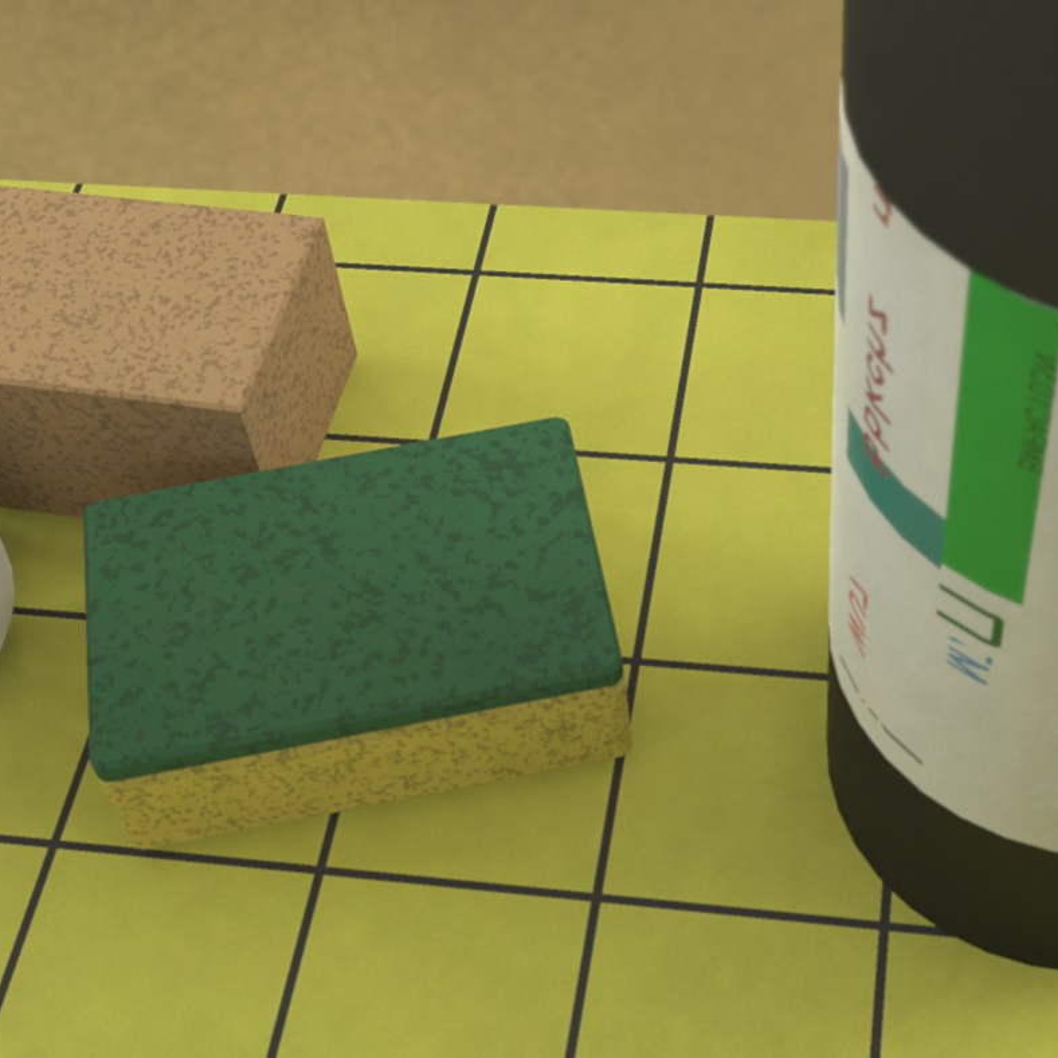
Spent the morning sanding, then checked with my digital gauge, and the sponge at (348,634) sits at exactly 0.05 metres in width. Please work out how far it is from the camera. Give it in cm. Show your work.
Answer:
Real span = 5.0 cm (from the question)
Edges: (308, 463), (374, 803)
Span in pixels = √((374 − 308)² + (803 − 463)²) = 346 px
Focal length ≈ 2030 px
Depth = focal length × real span / span in pixels = 2030 × 5.0 / 346 = 29.3 cm
